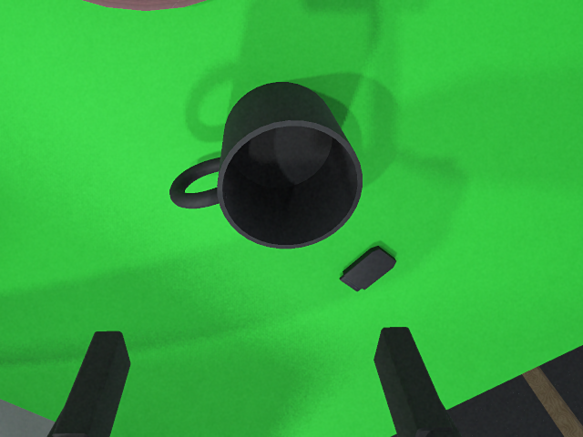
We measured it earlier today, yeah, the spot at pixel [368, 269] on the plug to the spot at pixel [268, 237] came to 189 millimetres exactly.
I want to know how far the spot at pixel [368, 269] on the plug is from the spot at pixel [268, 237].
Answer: 189 millimetres.
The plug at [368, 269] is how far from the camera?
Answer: Around 478 millimetres.
